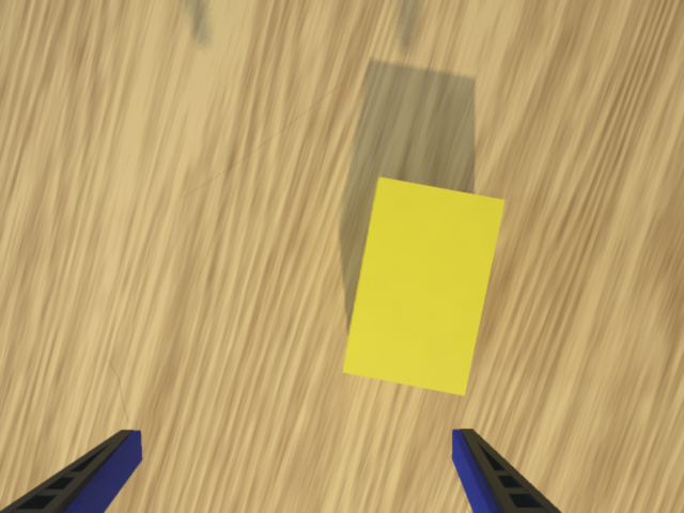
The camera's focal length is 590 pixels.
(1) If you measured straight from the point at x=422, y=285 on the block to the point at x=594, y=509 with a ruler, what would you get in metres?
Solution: Around 0.151 meters.
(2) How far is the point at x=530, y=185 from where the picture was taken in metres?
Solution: Around 0.263 meters.
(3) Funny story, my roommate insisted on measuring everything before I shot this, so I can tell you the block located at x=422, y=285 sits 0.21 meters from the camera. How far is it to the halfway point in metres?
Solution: 0.105 meters.
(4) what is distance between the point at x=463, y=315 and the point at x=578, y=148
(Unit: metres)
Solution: Around 0.106 meters.
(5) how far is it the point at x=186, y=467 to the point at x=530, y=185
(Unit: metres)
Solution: Around 0.206 meters.
